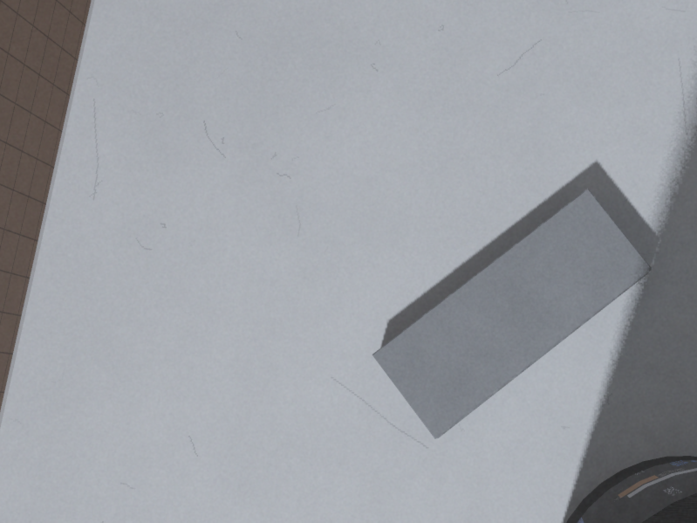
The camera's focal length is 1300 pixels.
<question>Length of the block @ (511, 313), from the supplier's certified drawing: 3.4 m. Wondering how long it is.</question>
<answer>I think there's been a mix-up: it looks like 3.4 in, not 3.4 m.</answer>
